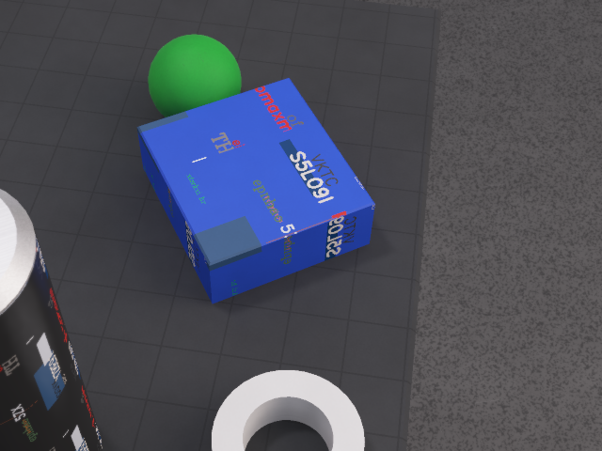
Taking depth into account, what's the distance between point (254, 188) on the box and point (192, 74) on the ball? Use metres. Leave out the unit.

0.064

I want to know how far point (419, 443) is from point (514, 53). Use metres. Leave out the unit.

0.682

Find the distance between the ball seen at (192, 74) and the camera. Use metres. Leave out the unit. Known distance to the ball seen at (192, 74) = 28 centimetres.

0.28

